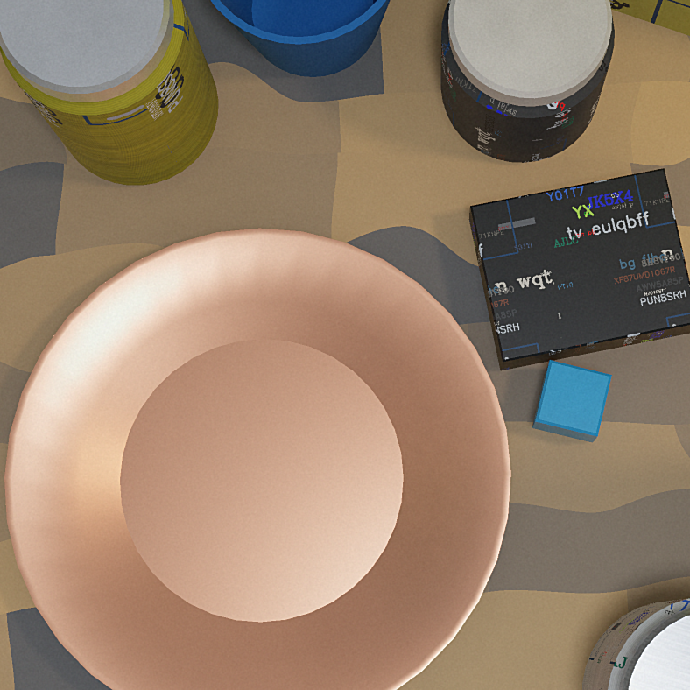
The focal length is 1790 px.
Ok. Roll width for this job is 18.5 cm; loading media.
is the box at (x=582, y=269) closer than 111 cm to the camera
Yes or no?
yes
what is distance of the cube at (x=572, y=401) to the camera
74.5 cm
